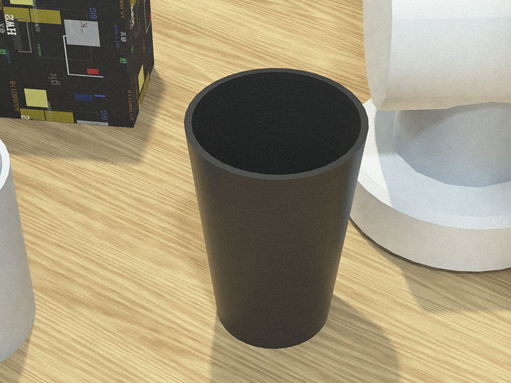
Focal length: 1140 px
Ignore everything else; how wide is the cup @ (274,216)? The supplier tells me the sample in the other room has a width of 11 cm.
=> roughly 6.5 cm
